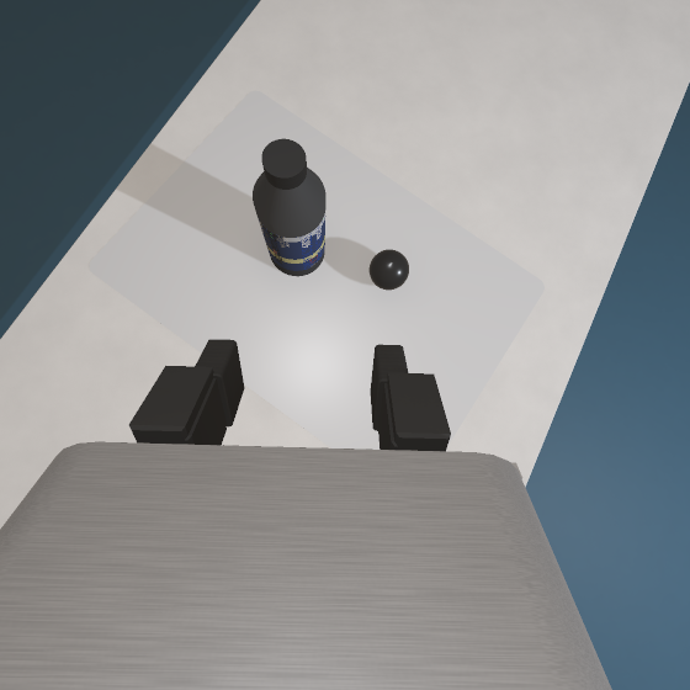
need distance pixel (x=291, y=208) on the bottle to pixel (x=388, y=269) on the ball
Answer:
115 mm
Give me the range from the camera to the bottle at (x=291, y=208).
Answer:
274 mm
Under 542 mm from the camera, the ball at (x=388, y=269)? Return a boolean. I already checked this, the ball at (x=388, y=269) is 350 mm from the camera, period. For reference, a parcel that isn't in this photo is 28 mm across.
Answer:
true
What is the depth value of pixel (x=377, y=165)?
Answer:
414 mm
